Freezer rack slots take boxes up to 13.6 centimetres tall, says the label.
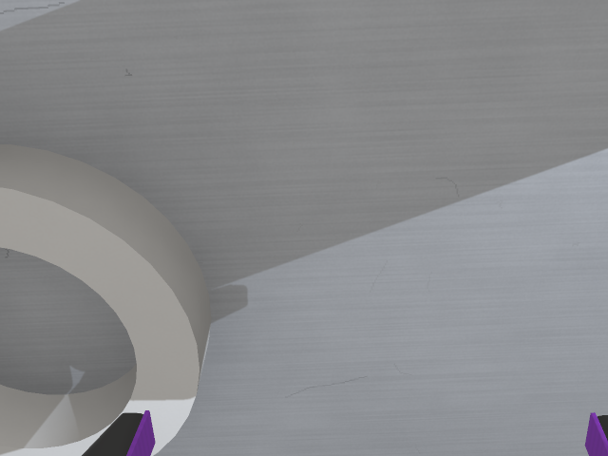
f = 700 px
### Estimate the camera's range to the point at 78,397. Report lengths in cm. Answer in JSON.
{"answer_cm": 24.3}

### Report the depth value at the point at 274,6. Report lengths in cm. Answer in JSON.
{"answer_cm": 17.7}

